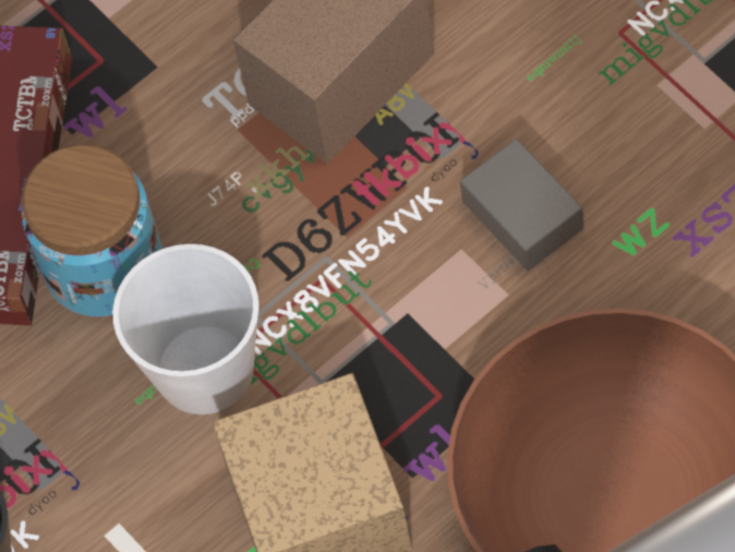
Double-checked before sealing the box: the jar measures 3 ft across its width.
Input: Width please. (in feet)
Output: That 3 ft doesn't fit this picture. I'd estimate 0.2 ft.
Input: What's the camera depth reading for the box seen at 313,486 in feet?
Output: Somewhere near 6.2 ft.
